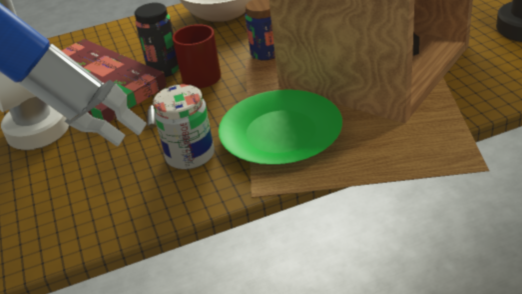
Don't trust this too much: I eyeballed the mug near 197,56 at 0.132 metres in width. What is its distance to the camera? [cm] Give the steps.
Actual size ≈ 6.9 cm
Opposite edges: (177, 60), (217, 52)
Size in the image = √((217 − 177)² + (60 − 52)²) = 41 px
Focal length ≈ 650 px
Depth = focal length × actual size / size in the image = 650 × 6.9 / 41 = 109.4 cm
